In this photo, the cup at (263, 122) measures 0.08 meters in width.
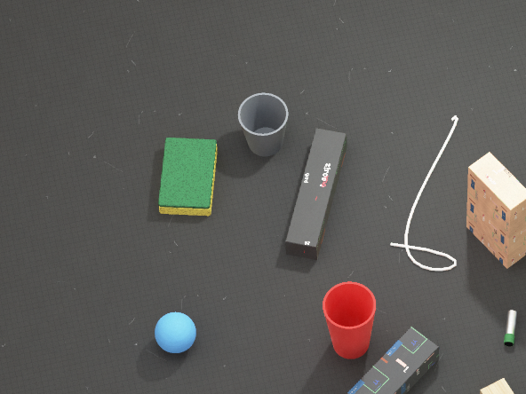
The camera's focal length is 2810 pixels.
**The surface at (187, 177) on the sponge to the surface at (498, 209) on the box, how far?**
0.58 meters

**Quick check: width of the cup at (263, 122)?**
0.08 meters

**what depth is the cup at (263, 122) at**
5.07 meters

